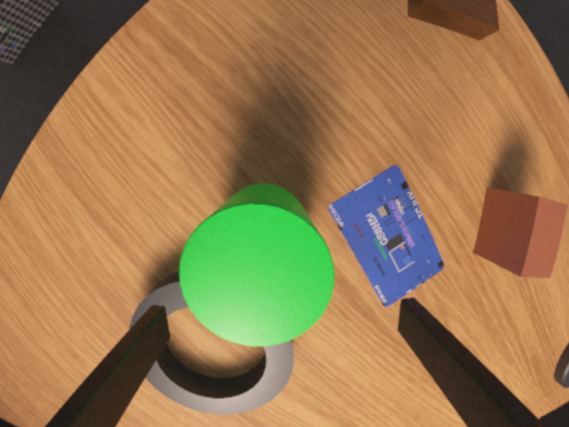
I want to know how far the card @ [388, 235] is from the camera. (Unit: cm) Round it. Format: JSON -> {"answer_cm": 19}
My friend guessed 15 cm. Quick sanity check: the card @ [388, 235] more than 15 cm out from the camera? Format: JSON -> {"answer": true}
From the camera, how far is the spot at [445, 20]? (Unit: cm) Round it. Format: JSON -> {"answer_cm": 16}
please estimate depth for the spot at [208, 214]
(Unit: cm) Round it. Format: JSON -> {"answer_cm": 19}
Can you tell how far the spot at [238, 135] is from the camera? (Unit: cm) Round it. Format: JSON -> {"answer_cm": 18}
